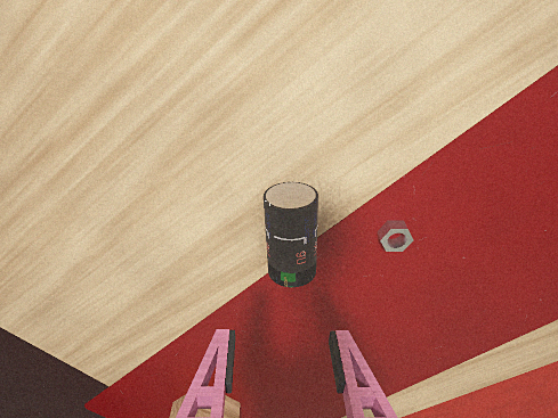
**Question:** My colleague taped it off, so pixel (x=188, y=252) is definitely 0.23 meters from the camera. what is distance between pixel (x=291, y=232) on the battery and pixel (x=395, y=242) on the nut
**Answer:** Approximately 0.071 meters.

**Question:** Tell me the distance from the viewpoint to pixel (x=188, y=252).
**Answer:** 0.23 meters.

